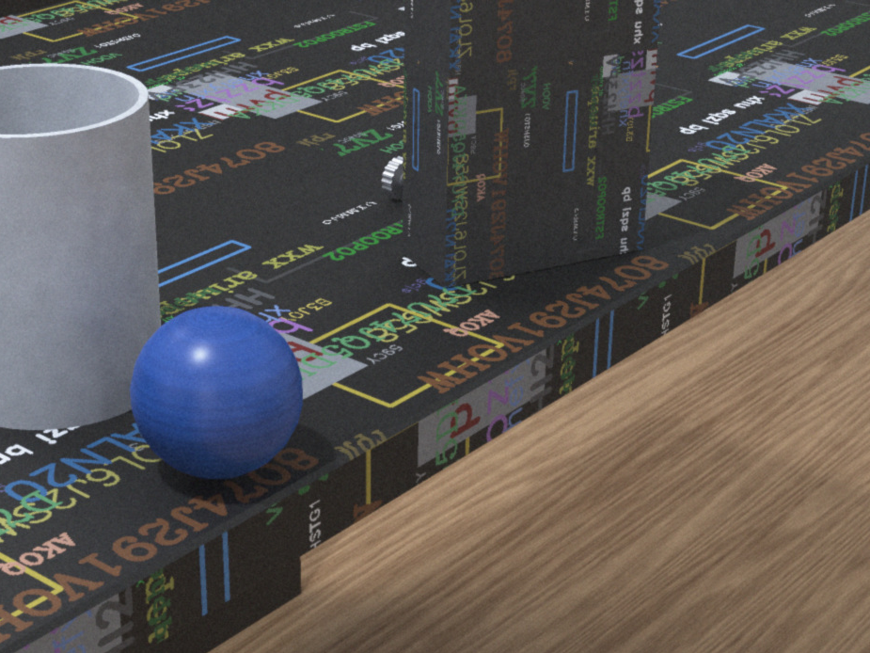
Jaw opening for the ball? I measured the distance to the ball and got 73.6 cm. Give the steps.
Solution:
Distance from the camera ≈ 73.6 cm (given)
Edges: (130, 392), (302, 392)
Size in the image = 302 − 130 = 172 px
Focal length ≈ 1820 px
Physical size = distance from the camera × size in the image / focal length = 73.6 × 172 / 1820 = 7.0 cm
